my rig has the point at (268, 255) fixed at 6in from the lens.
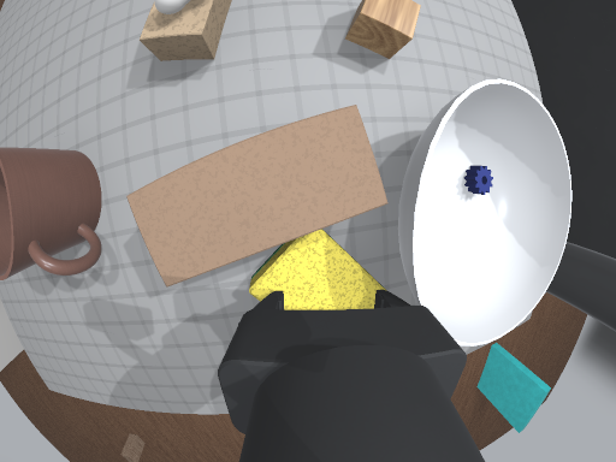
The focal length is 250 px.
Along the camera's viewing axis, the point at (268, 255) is 6in out.
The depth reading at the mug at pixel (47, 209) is 3in.
